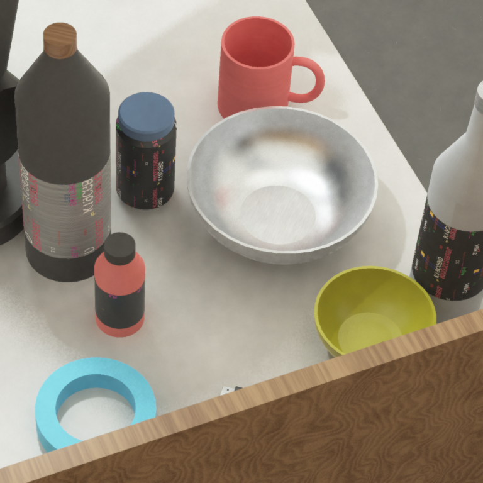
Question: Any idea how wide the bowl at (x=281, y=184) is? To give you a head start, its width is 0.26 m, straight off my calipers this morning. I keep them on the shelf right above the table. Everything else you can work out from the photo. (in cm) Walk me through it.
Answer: Actual span: about 26.0 cm (from the question)
Answer: 26.0 cm
